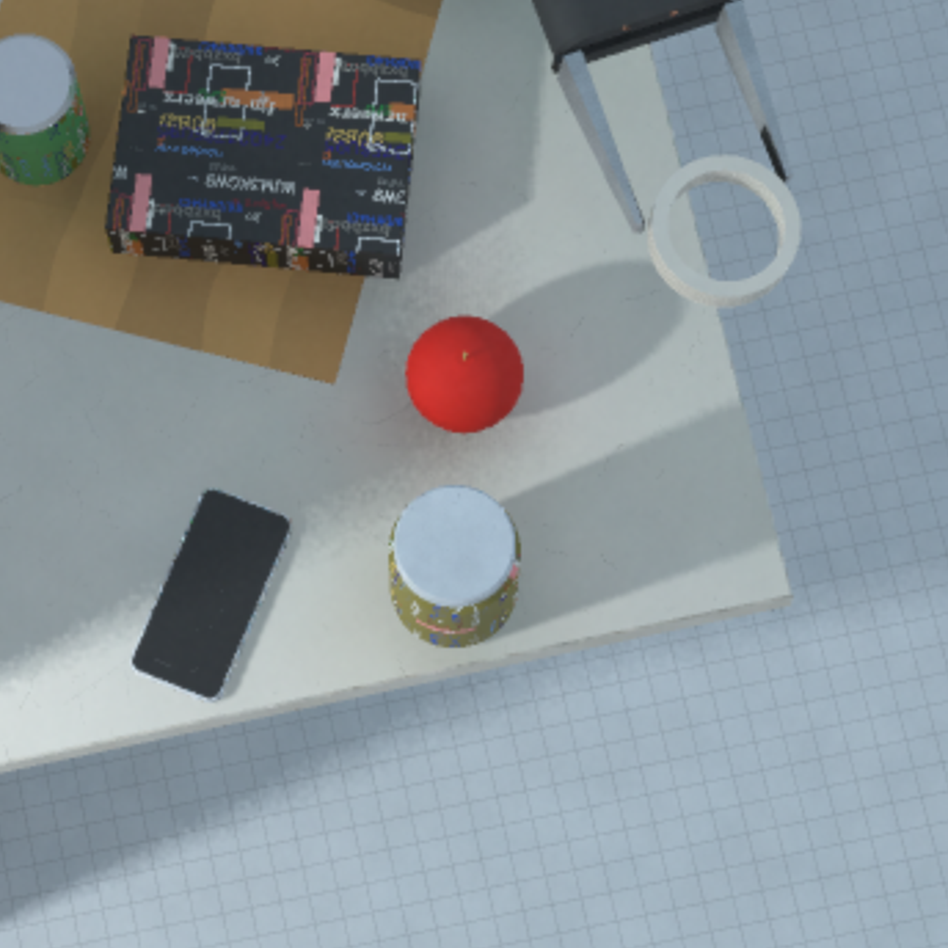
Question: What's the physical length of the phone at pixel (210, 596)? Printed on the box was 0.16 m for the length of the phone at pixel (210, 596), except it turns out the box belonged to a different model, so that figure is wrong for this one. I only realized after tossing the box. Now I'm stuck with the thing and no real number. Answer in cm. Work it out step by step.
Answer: Distance ≈ 250.3 cm
Edge pixels: (172, 686), (251, 501)
Apparent span = sqrt((251 - 172)^2 + (686 - 501)^2) = 201 px
Focal length ≈ 3660 px
Real span = distance * apparent span / focal length = 250.3 * 201 / 3660 = 13.7 cm
